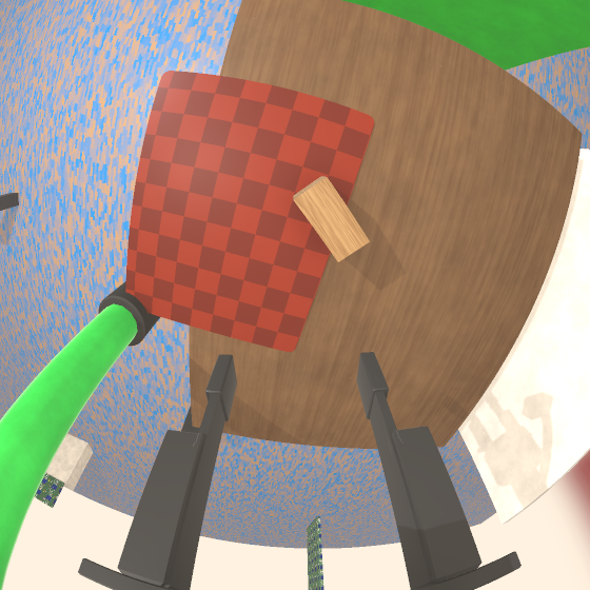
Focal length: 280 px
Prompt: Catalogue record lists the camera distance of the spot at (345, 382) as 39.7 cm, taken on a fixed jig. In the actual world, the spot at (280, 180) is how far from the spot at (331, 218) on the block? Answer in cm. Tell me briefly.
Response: I get 7.7 cm.

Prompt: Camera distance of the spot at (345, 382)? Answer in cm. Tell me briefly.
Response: The stated value is 39.7 cm.

